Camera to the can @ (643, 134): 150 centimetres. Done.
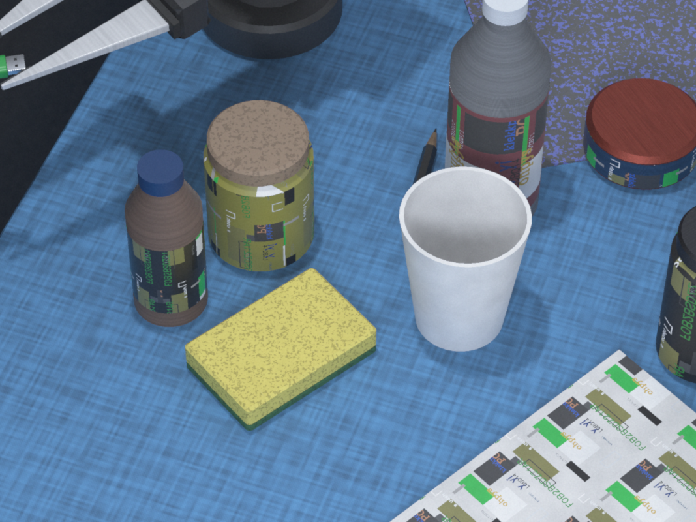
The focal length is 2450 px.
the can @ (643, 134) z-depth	150 centimetres
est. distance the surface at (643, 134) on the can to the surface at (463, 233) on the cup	14 centimetres
